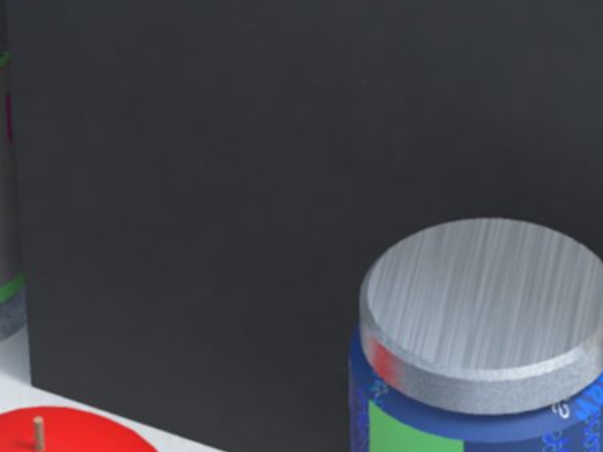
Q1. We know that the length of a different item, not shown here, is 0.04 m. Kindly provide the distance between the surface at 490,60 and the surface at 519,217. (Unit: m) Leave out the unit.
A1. 0.05

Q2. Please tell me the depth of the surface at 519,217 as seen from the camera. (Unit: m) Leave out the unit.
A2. 1.37

